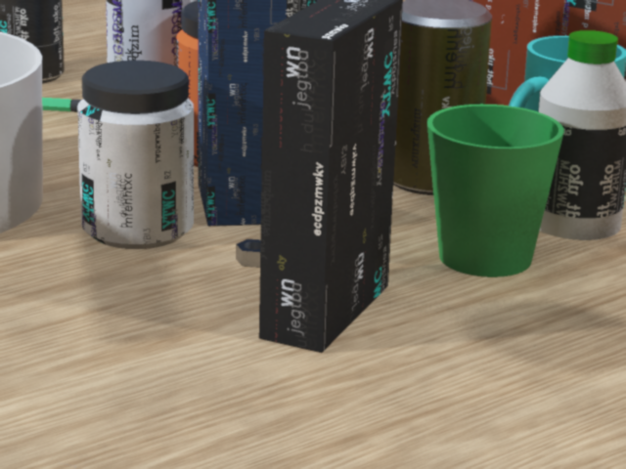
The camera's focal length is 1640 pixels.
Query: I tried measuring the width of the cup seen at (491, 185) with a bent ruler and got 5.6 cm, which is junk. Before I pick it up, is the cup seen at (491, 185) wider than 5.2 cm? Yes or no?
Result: yes
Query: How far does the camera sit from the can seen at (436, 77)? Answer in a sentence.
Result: That's 106.8 cm.
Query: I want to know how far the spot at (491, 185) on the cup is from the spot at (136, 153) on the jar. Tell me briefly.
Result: roughly 21.1 cm
